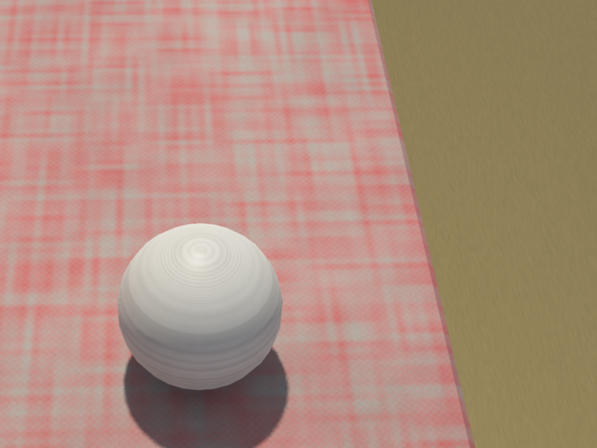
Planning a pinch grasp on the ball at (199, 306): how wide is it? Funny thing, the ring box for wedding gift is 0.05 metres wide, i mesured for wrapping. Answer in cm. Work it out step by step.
Distance ≈ 29.9 cm
Endpoints: (117, 306), (281, 306)
Span in pixels = 281 - 117 = 164 px
Focal length ≈ 1190 px
Real span = distance × span in pixels / focal length = 29.9 × 164 / 1190 = 4.1 cm
